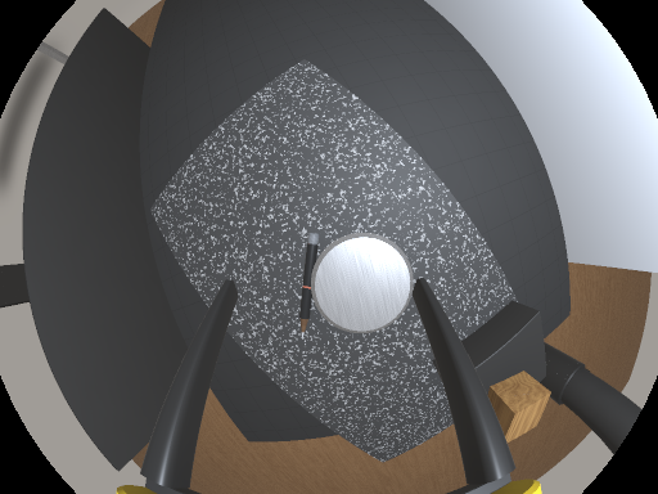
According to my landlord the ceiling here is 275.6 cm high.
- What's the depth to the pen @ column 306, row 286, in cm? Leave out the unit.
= 19.9
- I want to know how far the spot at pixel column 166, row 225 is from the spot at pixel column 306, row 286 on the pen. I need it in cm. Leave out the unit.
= 19.5
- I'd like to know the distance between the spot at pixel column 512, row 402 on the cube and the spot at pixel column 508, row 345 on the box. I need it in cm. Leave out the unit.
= 5.7
